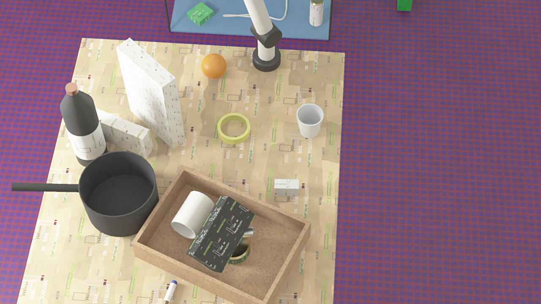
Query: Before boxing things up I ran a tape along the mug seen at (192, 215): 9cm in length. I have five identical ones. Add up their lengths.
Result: 45cm
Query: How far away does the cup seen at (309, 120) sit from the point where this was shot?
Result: 191cm
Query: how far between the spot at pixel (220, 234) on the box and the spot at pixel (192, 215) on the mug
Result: 8cm
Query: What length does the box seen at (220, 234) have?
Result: 13cm
